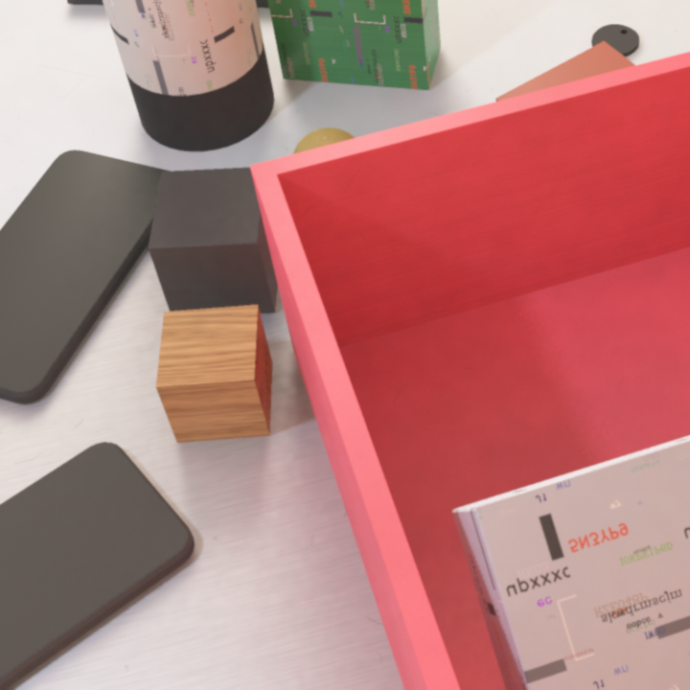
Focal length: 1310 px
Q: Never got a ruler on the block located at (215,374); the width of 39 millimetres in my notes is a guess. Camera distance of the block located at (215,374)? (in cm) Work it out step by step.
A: Actual size ≈ 5.3 cm
Opposite edges: (157, 378), (271, 369)
Size in pixels = sqrt((271 - 157)^2 + (378 - 369)^2) = 114 px
Distance = focal length * actual size / size in pixels = 1310 * 5.3 / 114 = 60.9 cm
